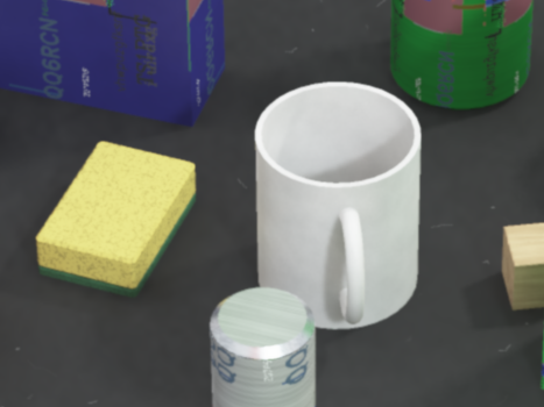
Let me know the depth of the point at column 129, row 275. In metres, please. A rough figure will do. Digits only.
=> 1.9
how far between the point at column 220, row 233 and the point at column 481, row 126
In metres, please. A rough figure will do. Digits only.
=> 0.2
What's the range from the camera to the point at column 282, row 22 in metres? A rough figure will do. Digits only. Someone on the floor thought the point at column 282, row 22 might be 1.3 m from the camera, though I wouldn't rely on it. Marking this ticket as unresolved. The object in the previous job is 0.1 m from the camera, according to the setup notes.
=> 2.1
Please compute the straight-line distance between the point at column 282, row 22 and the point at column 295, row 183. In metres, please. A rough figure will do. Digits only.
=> 0.3
